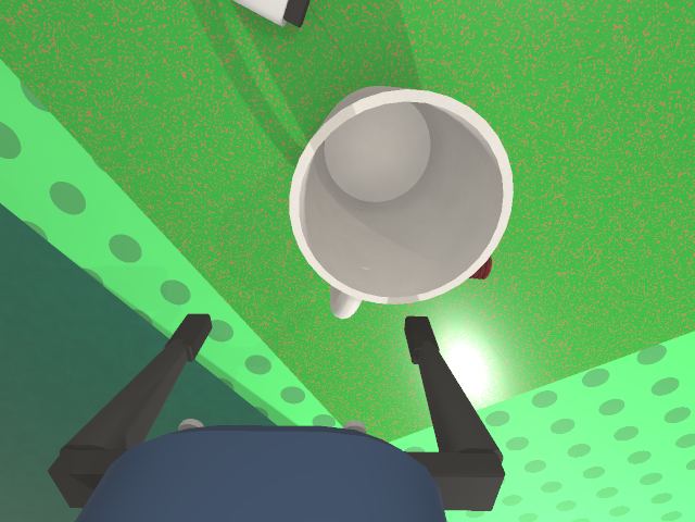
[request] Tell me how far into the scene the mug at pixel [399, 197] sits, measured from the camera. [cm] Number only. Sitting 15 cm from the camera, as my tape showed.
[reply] 15
